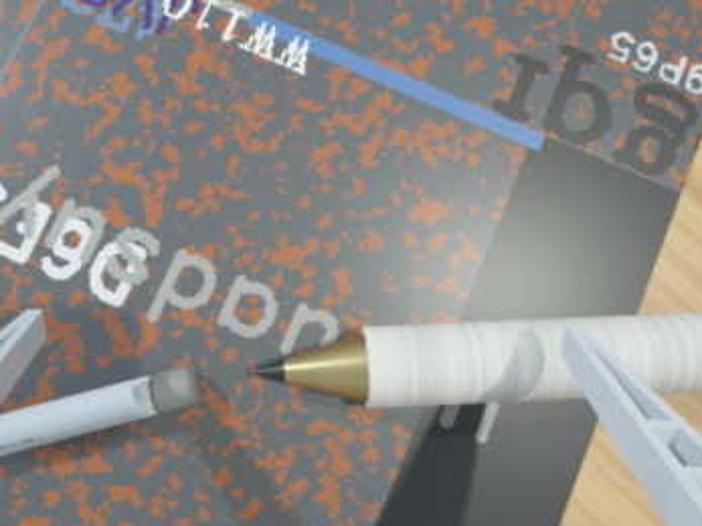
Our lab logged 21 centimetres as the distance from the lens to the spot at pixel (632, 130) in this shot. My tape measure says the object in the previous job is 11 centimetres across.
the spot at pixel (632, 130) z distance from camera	21 centimetres.
